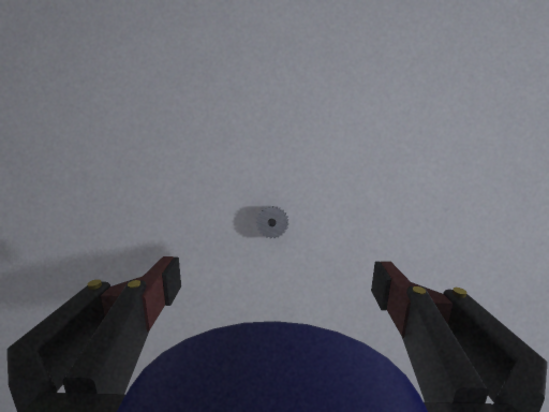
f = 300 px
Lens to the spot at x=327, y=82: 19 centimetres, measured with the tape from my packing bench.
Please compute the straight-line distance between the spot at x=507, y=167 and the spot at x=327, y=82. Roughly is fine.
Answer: I get 12 centimetres.
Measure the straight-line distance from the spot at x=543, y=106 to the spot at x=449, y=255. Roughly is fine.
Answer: Straight line: 10 centimetres.
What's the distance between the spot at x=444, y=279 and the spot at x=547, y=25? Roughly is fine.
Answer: I get 16 centimetres.
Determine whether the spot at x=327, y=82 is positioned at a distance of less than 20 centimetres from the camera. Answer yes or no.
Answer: yes
